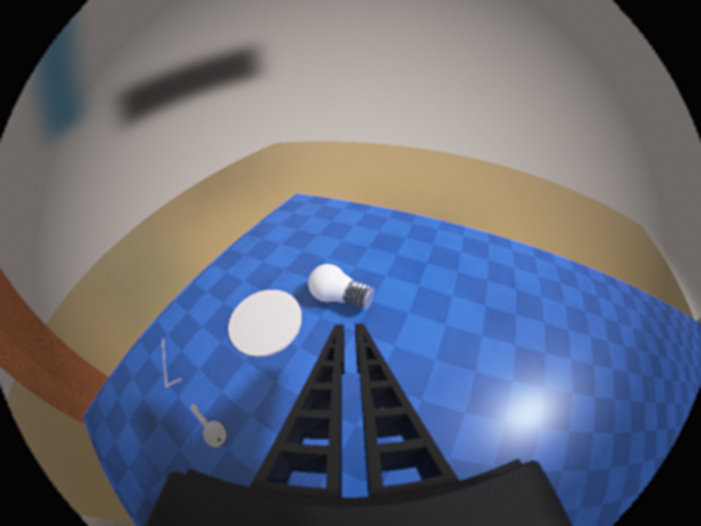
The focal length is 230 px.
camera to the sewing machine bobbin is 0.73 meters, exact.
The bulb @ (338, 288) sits 0.24 meters from the camera.
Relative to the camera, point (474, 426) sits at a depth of 0.147 meters.
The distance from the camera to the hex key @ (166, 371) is 0.195 meters.
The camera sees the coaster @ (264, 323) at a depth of 0.244 meters.
